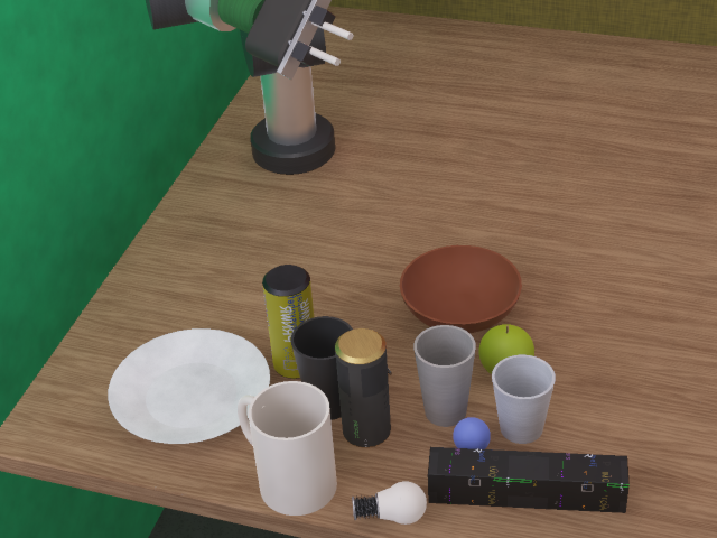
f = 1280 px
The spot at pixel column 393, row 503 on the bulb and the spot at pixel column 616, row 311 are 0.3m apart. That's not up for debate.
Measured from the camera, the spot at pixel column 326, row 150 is 1.29m away.
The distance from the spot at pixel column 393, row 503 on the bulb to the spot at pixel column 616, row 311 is 0.3m.
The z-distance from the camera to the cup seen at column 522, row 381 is 1m.
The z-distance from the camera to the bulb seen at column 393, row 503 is 0.92m.
